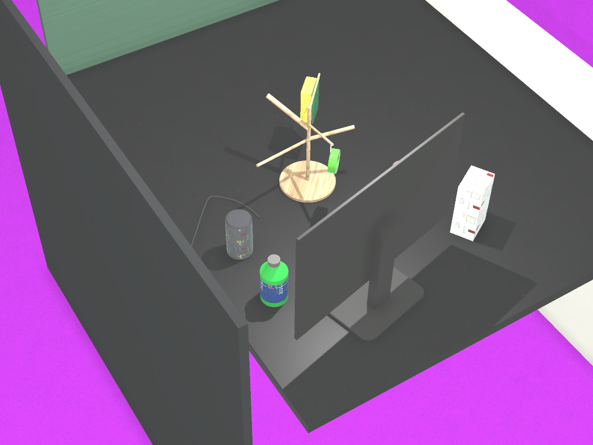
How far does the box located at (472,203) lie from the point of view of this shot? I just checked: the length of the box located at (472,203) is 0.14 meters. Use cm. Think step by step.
Actual size ~ 14.0 cm (given)
Endpoints: (464, 237), (479, 168)
Size in the image = sqrt((479 - 464)**2 + (237 - 168)**2) = 71 px
Focal length ~ 1020 px
Distance = focal length * actual size / size in the image = 1020 * 14.0 / 71 = 201.1 cm
